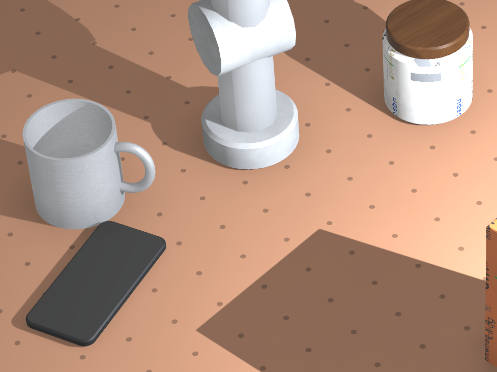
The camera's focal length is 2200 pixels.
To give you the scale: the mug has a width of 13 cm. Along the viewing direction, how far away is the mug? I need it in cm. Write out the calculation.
Physical size ≈ 13.0 cm (given)
Endpoints: (34, 112), (117, 212)
Apparent size = √((117 − 34)² + (212 − 112)²) = 130 px
Depth = focal length × physical size ÷ apparent size = 2200 × 13.0 ÷ 130 = 220.0 cm
